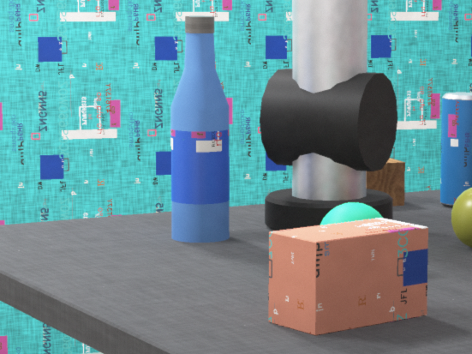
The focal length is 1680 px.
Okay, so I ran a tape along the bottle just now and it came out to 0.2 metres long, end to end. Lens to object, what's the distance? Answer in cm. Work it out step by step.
Physical size = 20.0 cm (as stated)
Edge pixels: (200, 15), (200, 242)
Size in the image = 242 - 15 = 227 px
Distance = focal length * physical size / size in the image = 1680 * 20.0 / 227 = 148.0 cm
